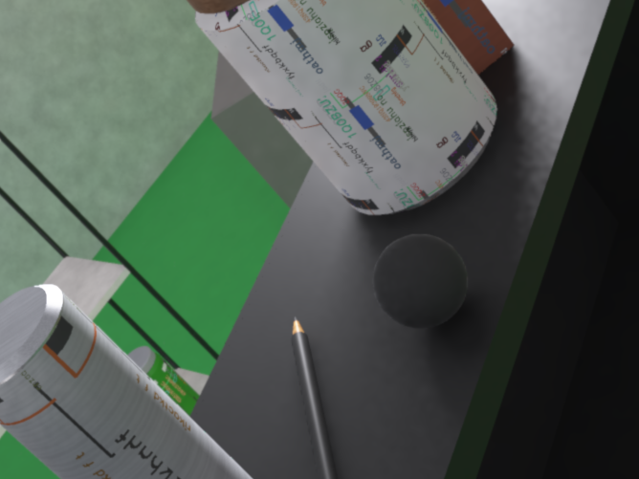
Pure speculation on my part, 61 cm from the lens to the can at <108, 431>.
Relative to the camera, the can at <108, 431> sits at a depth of 56 cm.
